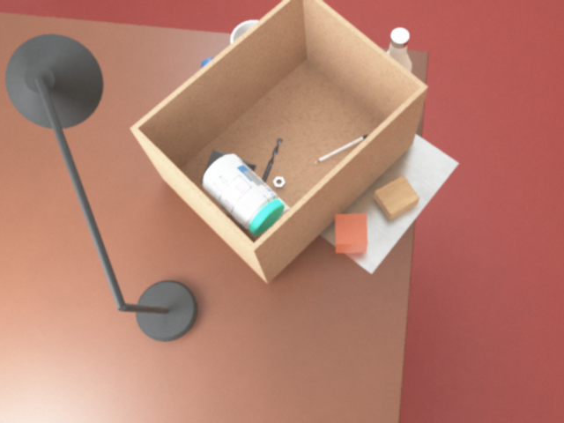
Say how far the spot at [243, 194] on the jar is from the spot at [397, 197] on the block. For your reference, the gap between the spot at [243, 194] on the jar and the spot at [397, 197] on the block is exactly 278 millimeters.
278 millimeters

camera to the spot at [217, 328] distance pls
989 millimeters

